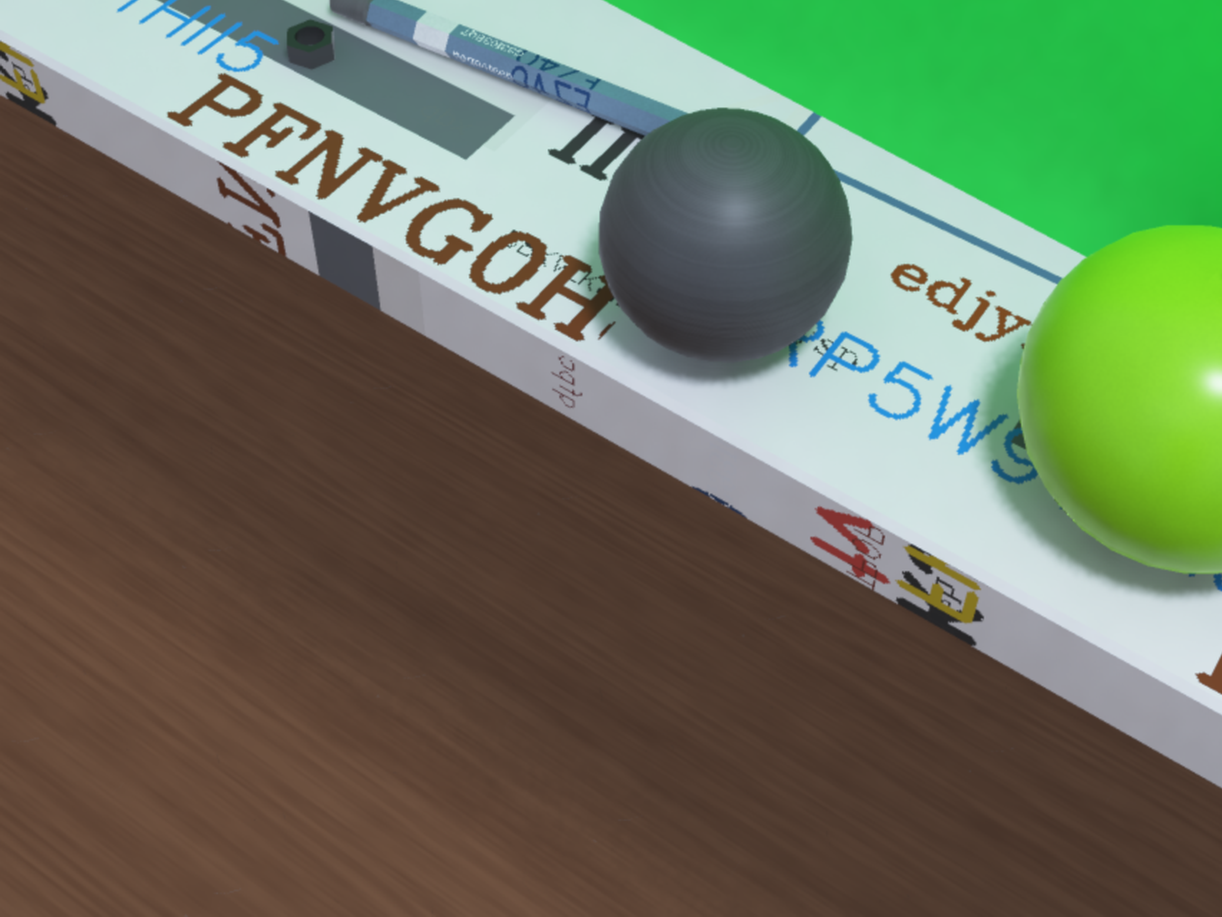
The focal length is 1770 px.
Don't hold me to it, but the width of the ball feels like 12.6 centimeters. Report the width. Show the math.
Distance ≈ 41.5 cm
Endpoints: (598, 234), (851, 234)
Apparent size = 851 - 598 = 253 px
True size = distance × apparent size / focal length = 41.5 × 253 / 1770 = 5.9 cm
